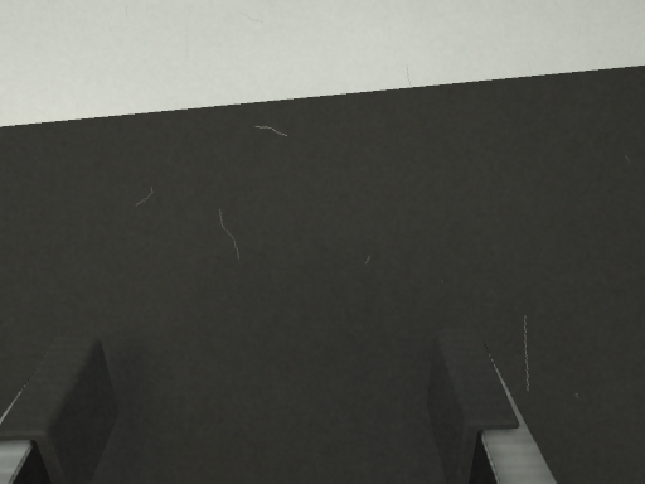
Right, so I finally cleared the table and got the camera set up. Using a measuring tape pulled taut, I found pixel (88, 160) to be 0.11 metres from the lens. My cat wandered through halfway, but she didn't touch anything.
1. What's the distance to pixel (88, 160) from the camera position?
0.11 metres.
